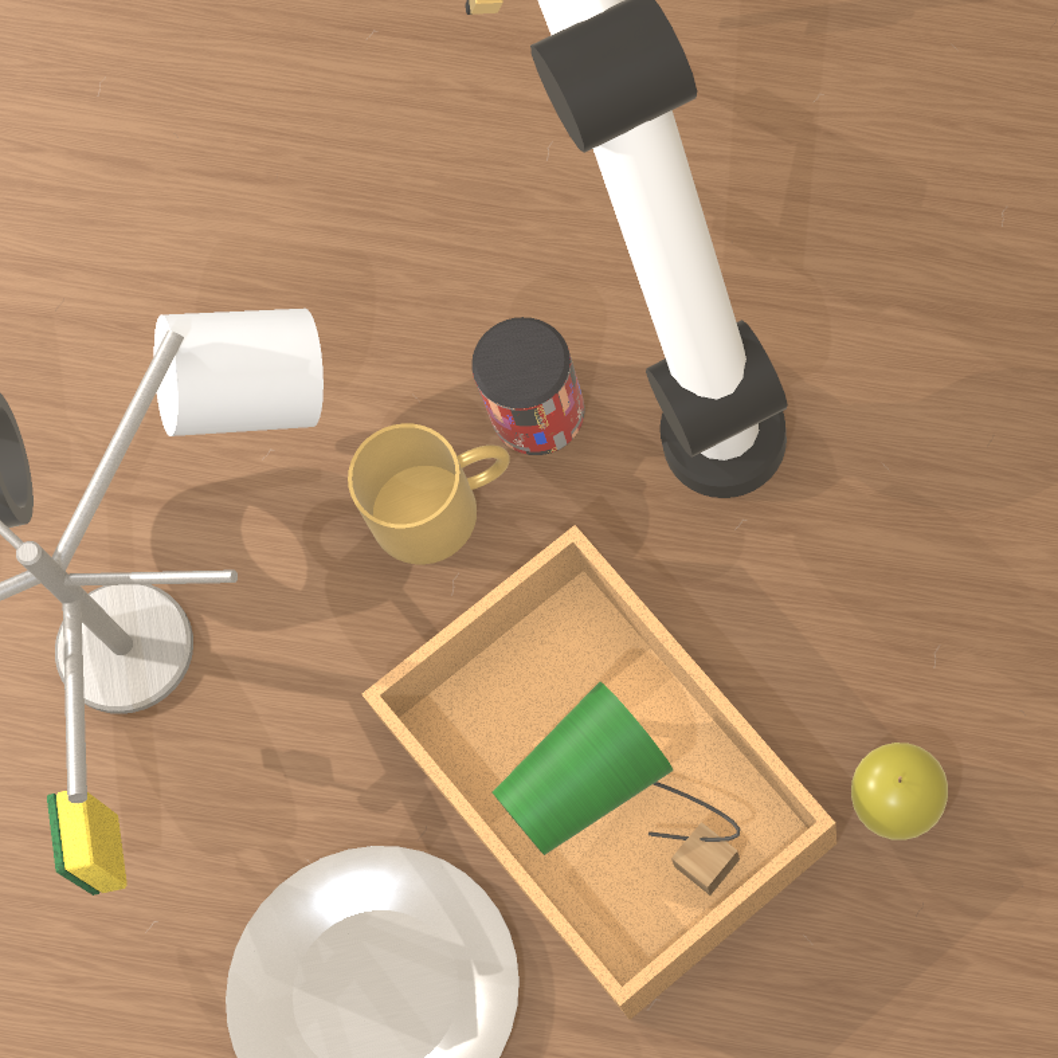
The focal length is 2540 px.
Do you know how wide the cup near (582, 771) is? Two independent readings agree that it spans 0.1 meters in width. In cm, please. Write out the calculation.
Physical size ≈ 10.0 cm, as given
No estimate is needed, so the answer is 10.0 cm.
